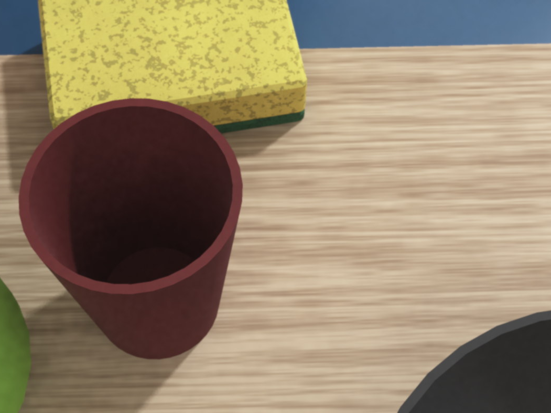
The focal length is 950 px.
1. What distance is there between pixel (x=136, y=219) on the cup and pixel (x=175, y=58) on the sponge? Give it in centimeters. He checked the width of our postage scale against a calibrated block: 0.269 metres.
7.2
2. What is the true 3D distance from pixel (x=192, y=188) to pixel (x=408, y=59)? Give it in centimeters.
13.7
